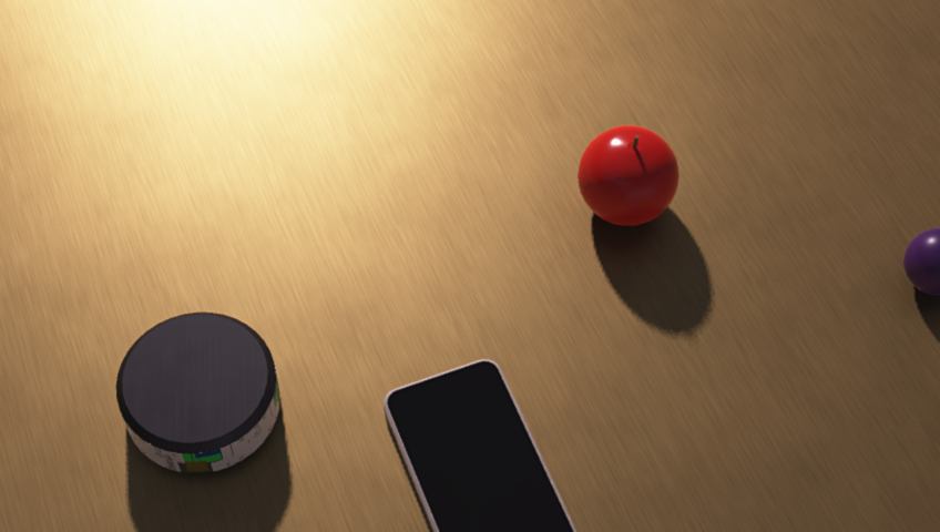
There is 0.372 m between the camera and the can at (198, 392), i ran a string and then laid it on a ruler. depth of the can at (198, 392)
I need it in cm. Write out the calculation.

Distance: about 37.2 cm, as given
There's nothing to calculate: the depth is 37.2 cm.
